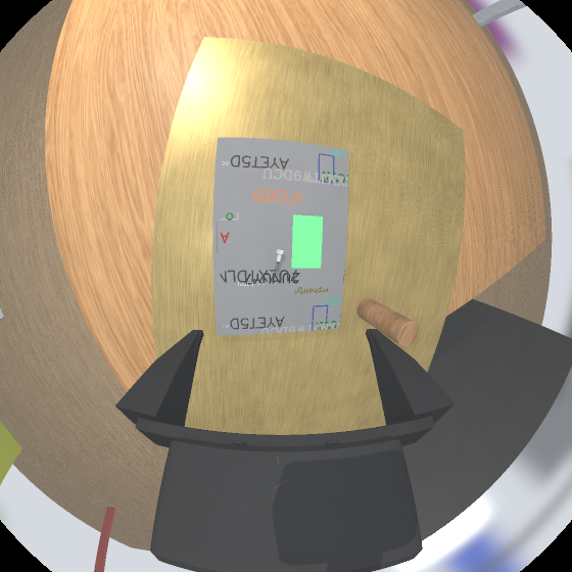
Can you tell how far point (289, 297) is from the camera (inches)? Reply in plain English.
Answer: Approximately 8.8 in.
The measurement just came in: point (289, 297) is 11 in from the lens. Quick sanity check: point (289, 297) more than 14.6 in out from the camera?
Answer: No.
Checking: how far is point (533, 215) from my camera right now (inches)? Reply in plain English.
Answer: It's 16.8 in away.
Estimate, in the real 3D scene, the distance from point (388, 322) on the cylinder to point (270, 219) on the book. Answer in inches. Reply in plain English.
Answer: 7.1 in
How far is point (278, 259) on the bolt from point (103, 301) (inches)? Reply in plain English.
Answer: 9.5 in
